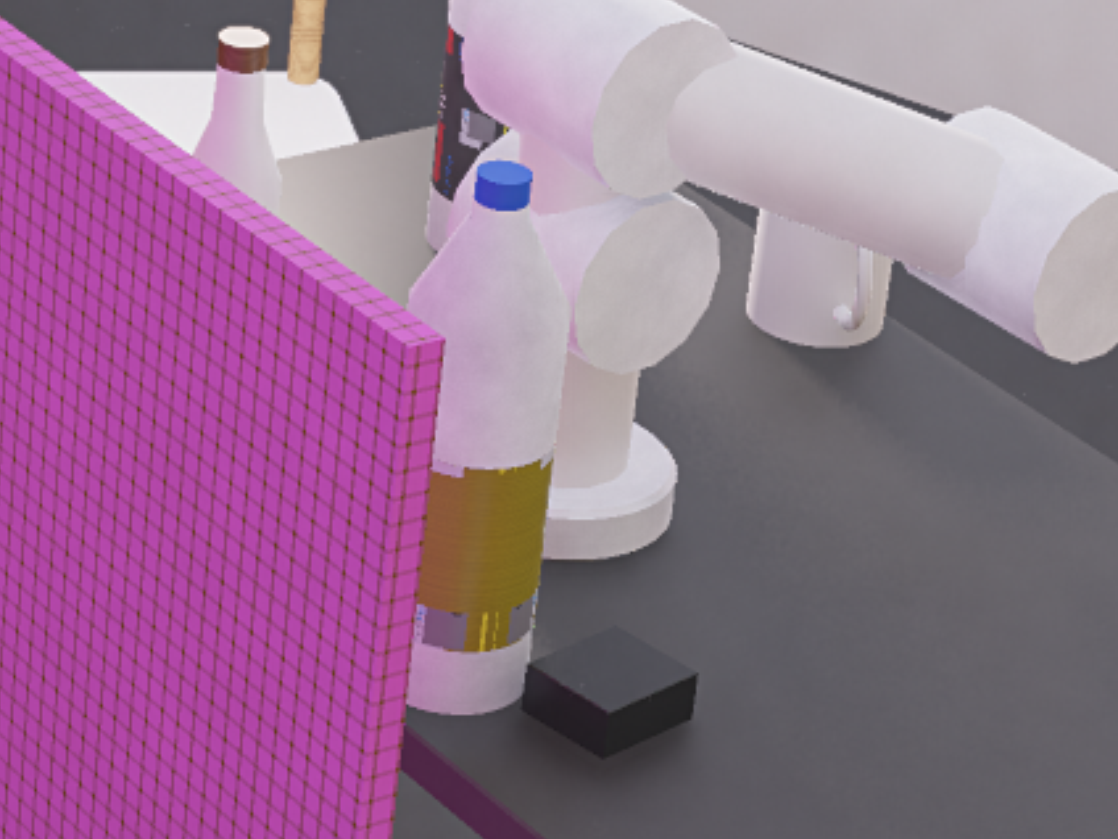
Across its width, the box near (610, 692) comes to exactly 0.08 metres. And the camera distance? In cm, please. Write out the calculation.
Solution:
Real size = 8.0 cm (your figure)
Edges: (548, 655), (668, 727)
Size in the image = sqrt((668 - 548)^2 + (727 - 655)^2) = 140 px
Focal length ≈ 4980 px
Depth = focal length * real size / size in the image = 4980 * 8.0 / 140 = 284.6 cm
